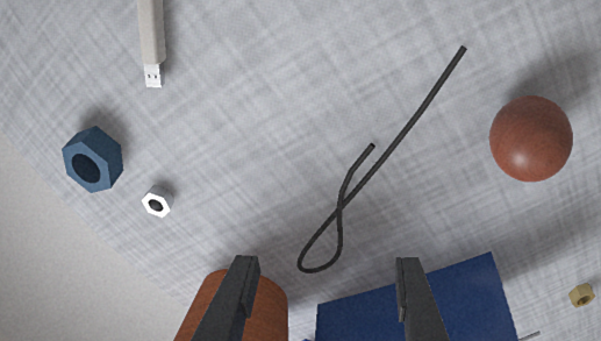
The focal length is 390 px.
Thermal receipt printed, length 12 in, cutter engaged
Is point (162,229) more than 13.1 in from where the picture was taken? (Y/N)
N
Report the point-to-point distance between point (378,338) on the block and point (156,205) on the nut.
6.2 in
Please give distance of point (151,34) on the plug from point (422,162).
5.7 in
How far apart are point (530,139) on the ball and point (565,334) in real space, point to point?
11.2 in
